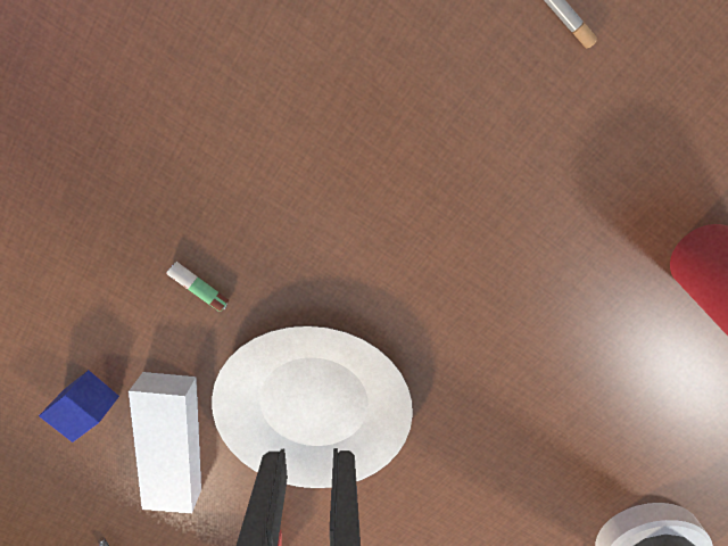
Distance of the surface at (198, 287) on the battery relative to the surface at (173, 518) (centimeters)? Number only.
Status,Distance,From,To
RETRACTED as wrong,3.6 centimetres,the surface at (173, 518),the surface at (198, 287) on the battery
23.8
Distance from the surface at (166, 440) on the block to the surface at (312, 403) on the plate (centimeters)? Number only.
11.2
